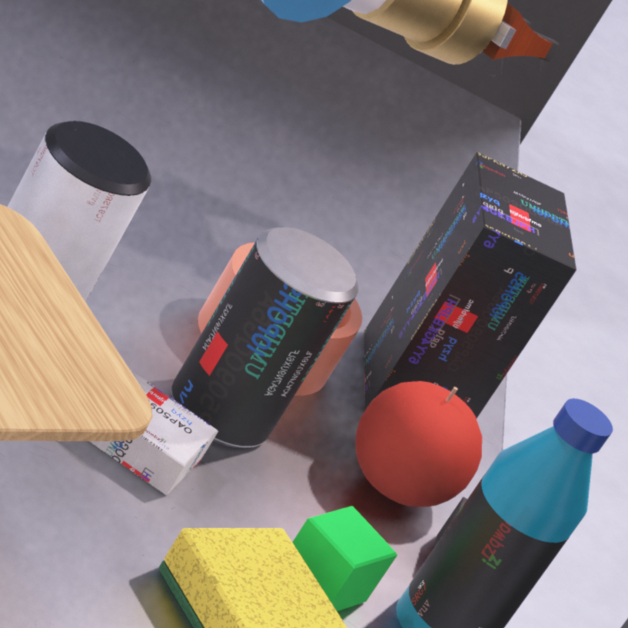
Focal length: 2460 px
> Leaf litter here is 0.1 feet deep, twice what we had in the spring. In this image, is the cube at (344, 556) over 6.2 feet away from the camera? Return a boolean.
False
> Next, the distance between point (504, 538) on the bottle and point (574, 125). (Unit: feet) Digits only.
8.9
